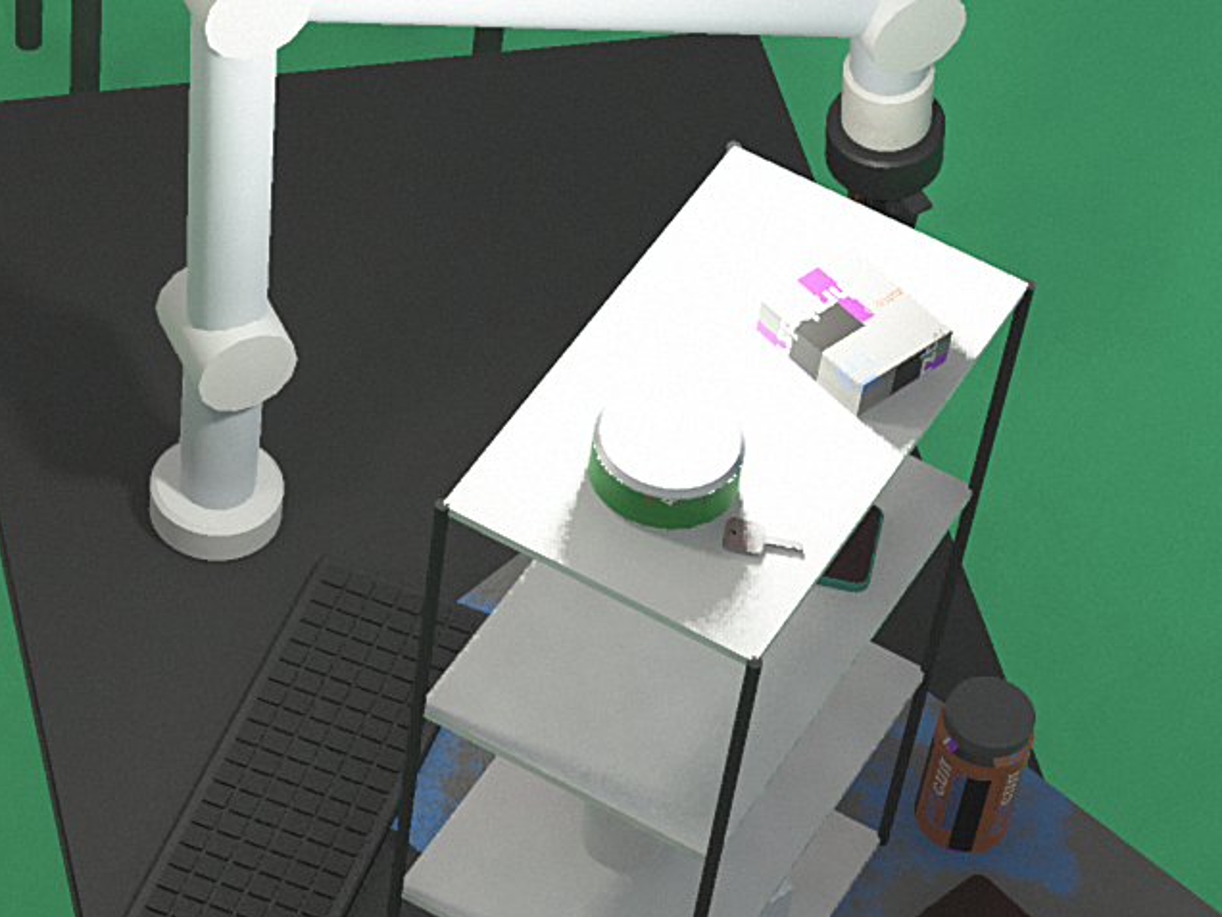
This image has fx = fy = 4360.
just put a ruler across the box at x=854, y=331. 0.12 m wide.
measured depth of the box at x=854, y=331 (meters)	3.35
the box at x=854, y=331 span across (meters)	0.12
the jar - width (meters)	0.09
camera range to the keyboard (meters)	3.98
